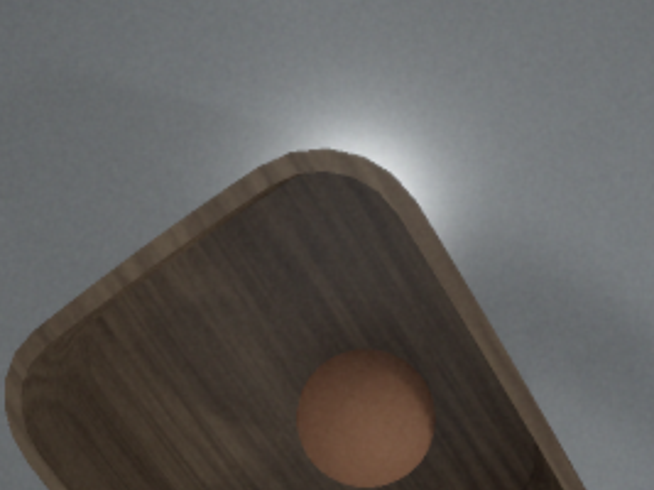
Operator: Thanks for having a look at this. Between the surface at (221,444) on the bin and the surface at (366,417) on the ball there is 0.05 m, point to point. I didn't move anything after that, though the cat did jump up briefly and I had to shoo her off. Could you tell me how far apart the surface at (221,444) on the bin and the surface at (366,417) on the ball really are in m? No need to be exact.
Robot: 0.05 m
